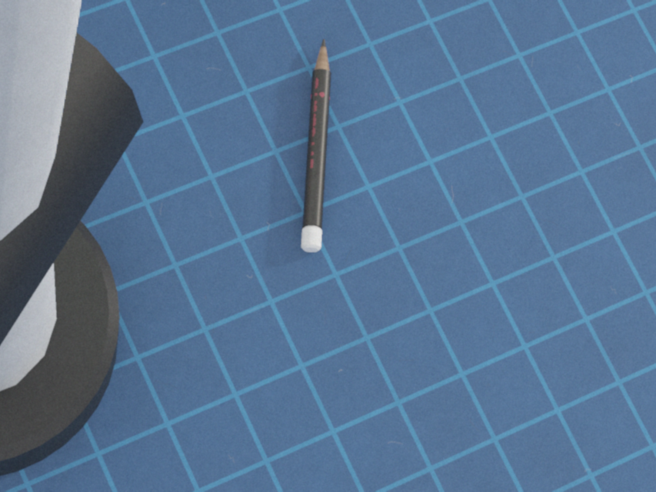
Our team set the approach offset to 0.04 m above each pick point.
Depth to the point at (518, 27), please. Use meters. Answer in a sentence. Along the camera's viewing axis, the point at (518, 27) is 0.76 m out.
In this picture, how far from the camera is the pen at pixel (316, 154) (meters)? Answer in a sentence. The camera is separated from the pen at pixel (316, 154) by 0.72 m.
